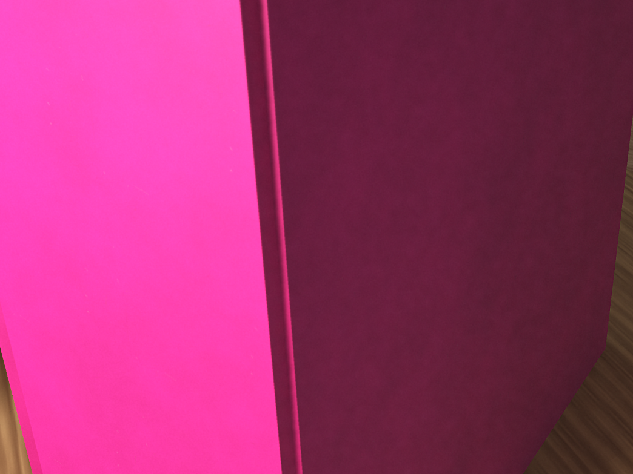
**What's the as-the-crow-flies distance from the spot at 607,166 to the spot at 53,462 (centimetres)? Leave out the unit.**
40.2

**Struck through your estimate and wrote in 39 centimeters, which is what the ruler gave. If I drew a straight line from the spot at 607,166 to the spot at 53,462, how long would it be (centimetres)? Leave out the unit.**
39

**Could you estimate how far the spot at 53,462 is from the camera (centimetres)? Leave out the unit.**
47.4

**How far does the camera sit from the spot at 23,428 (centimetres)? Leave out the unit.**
48.4

